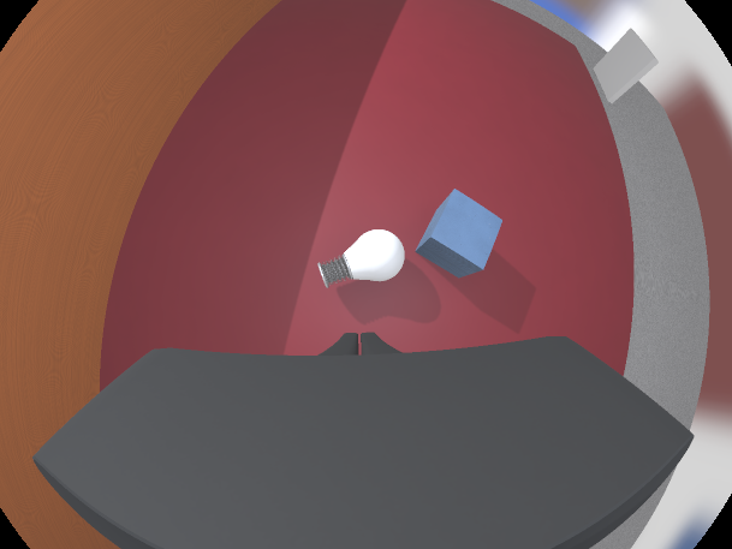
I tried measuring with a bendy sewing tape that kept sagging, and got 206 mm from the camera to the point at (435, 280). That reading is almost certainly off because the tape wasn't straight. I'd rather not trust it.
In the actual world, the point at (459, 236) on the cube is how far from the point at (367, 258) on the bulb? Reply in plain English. The distance from the point at (459, 236) on the cube to the point at (367, 258) on the bulb is 85 mm.
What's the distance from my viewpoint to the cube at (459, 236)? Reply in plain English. The camera sees the cube at (459, 236) at a depth of 225 mm.
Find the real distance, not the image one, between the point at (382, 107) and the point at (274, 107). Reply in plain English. The point at (382, 107) and the point at (274, 107) are 146 mm apart.
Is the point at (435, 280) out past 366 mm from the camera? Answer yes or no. No
